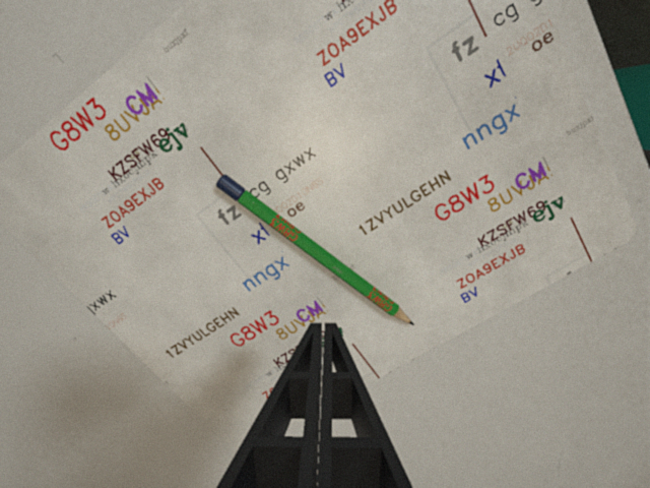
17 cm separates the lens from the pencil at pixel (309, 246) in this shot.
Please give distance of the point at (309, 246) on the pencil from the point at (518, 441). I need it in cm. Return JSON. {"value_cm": 18.3}
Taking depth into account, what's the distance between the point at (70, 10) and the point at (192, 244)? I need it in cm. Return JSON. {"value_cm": 10.6}
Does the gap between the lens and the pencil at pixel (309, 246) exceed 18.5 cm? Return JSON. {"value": false}
